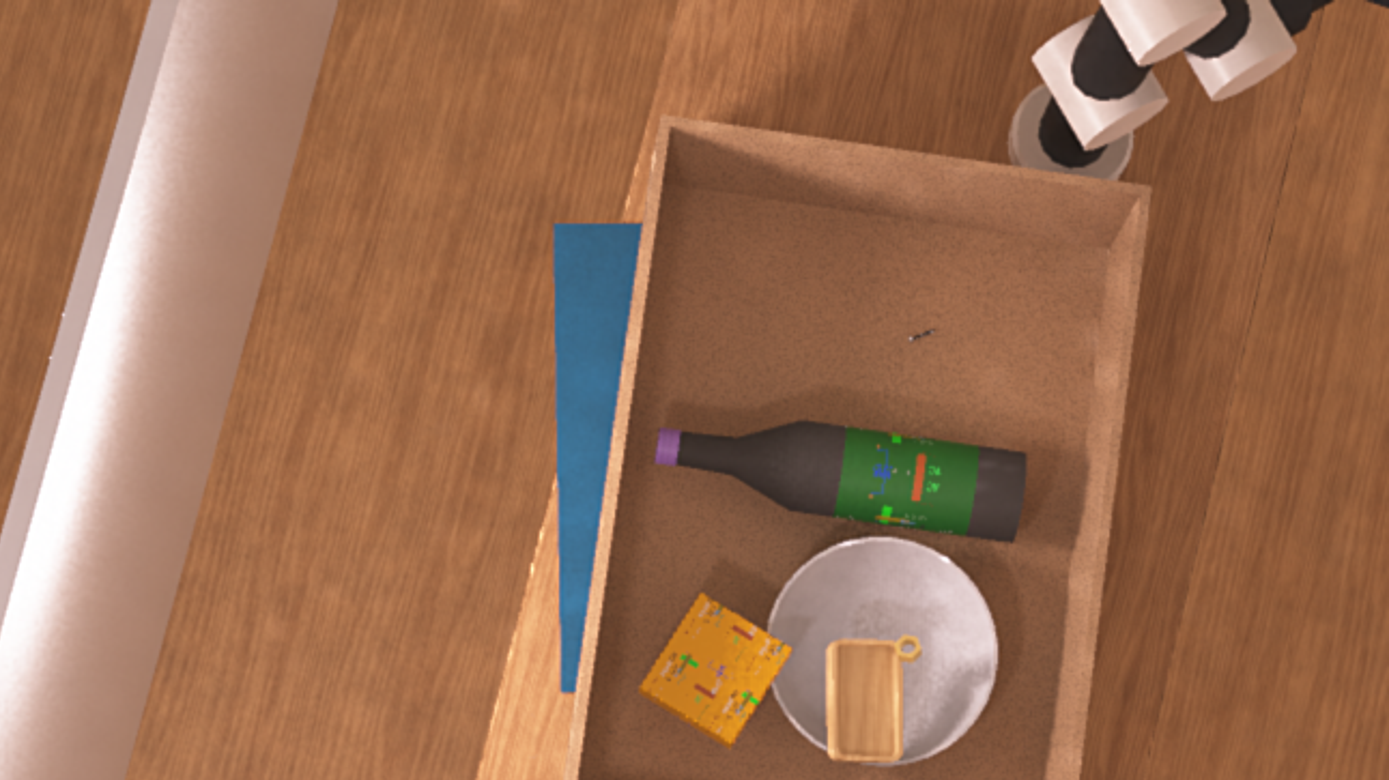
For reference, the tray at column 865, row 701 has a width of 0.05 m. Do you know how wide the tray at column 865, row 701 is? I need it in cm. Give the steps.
Actual size = 5.0 cm (from the question)
There's nothing to calculate: the width is 5.0 cm.
